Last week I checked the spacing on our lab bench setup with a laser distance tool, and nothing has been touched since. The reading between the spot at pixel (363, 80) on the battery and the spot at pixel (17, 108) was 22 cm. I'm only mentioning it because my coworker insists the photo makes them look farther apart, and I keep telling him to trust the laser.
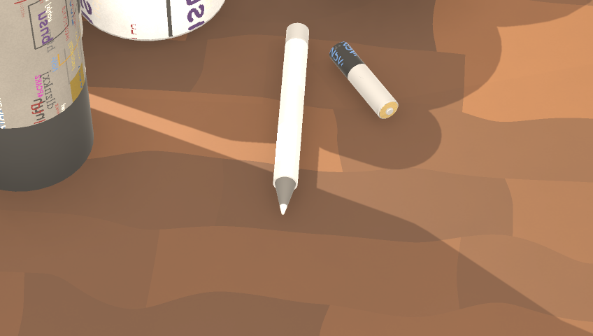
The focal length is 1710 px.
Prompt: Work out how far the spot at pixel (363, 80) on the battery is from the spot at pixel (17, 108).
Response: 22 cm

